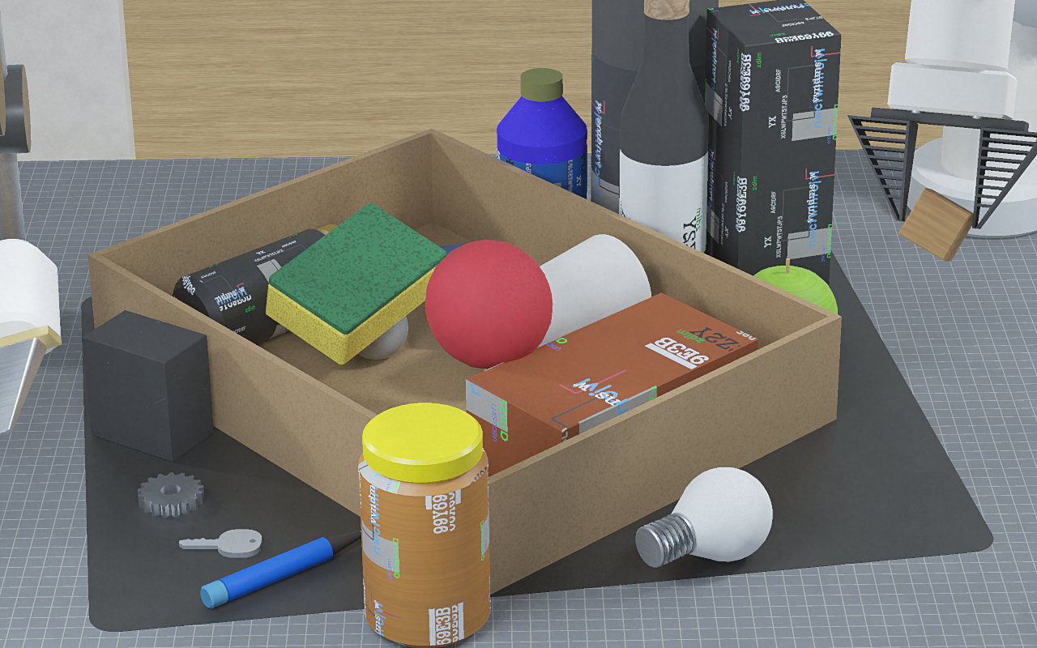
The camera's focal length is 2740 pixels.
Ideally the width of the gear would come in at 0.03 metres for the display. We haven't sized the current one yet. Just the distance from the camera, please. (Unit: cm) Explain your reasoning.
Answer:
Actual span ~ 4.0 cm
Opposite edges: (138, 497), (203, 492)
Span in pixels = sqrt((203 - 138)**2 + (497 - 492)**2) = 65 px
Distance = focal length * actual span / span in pixels = 2740 * 4.0 / 65 = 168.6 cm
